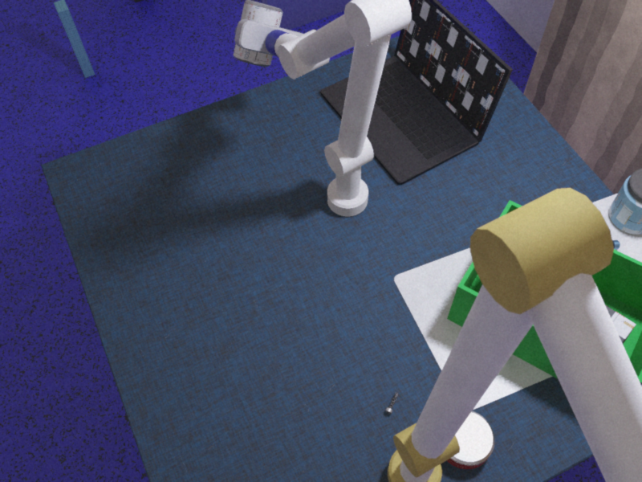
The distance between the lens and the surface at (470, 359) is 56.6 centimetres.
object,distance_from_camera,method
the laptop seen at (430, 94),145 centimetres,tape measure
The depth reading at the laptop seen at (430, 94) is 145 centimetres.
